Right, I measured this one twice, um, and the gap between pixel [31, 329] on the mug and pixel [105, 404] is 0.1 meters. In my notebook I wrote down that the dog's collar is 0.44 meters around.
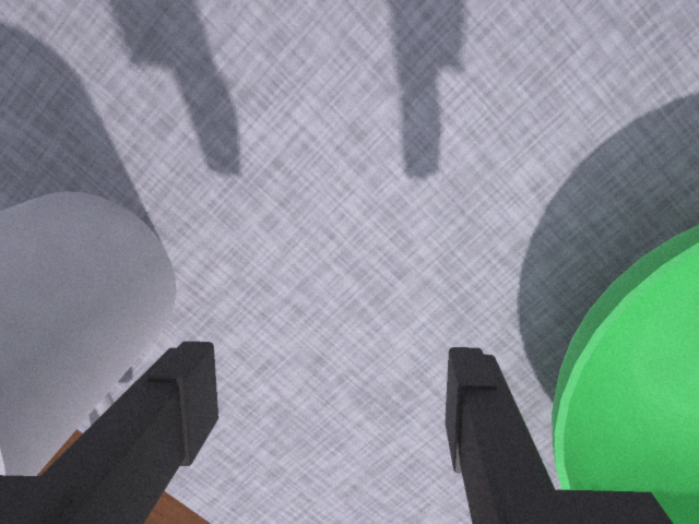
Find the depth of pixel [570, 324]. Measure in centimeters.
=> Approximately 26.3 cm
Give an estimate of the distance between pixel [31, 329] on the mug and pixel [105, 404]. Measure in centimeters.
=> 10 cm
